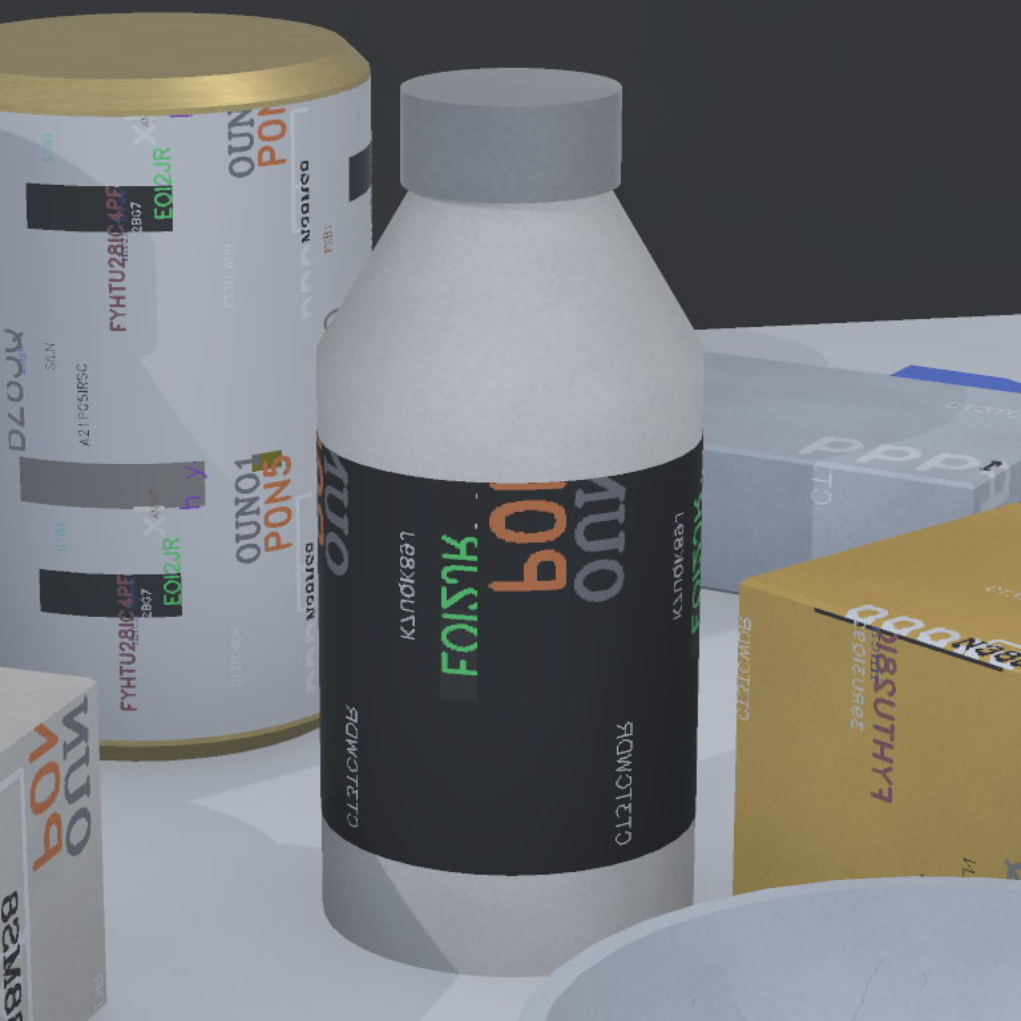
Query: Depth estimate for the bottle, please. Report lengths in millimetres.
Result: The bottle sits about 482 mm away.
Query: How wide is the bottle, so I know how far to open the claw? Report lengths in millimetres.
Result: It measures about 52 mm.
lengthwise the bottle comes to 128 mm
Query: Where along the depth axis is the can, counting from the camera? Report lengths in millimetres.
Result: Depth: 574 mm.
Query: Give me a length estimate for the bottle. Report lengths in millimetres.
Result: The answer is 128 mm.
